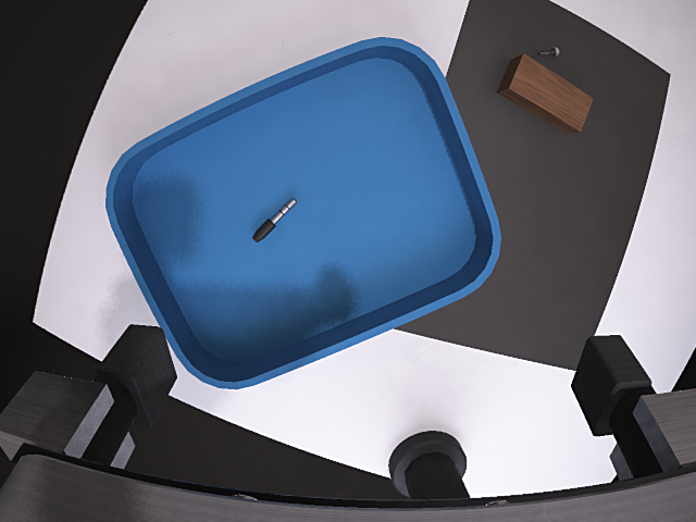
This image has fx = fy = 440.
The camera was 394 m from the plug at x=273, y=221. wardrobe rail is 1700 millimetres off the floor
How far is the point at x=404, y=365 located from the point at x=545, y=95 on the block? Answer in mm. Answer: 306 millimetres
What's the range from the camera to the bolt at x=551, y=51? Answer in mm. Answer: 378 millimetres
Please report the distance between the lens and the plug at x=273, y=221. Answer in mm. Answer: Roughly 394 millimetres. The 394 m figure must have the wrong number or unit.
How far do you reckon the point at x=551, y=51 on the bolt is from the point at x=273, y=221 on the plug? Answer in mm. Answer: 325 millimetres
